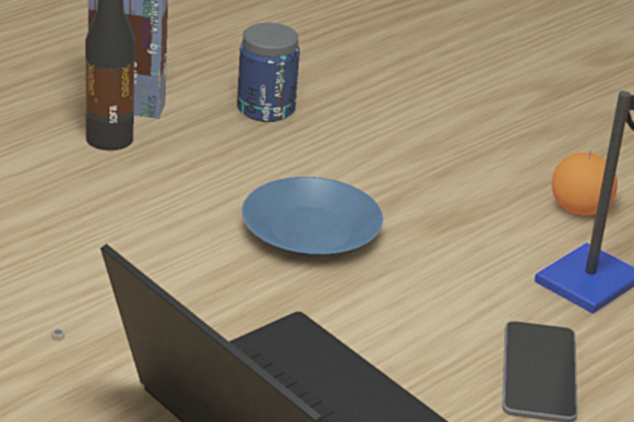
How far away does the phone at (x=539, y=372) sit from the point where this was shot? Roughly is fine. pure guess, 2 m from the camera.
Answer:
About 1.8 m from the camera.
